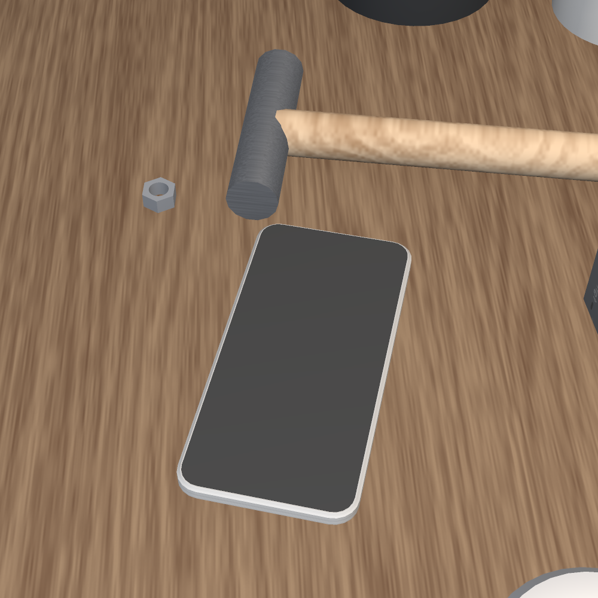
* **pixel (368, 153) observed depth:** 60.3 cm
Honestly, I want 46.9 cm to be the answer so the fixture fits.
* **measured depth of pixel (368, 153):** 60.3 cm
